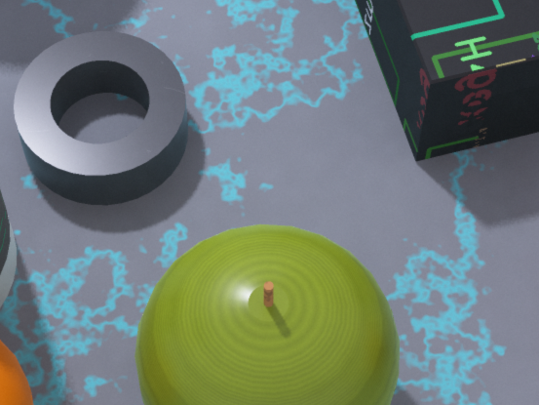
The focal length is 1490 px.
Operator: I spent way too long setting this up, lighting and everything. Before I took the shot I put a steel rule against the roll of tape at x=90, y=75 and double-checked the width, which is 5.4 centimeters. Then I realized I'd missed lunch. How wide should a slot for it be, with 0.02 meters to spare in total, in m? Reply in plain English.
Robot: It works out to 0.074 meters.
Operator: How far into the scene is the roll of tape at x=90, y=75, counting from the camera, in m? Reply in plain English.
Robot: 0.493 meters from the camera.
